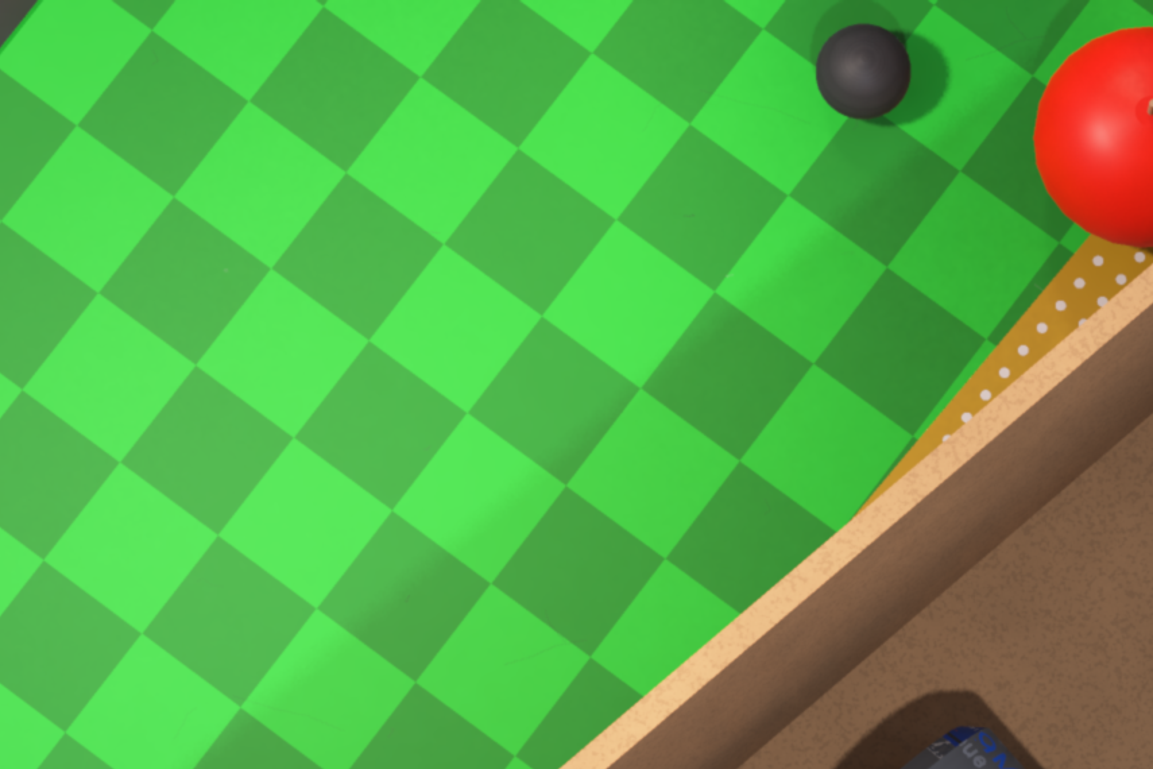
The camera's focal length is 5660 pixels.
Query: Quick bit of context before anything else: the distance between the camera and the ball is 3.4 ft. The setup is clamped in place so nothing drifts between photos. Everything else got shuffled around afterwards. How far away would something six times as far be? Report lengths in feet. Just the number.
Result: 20.4
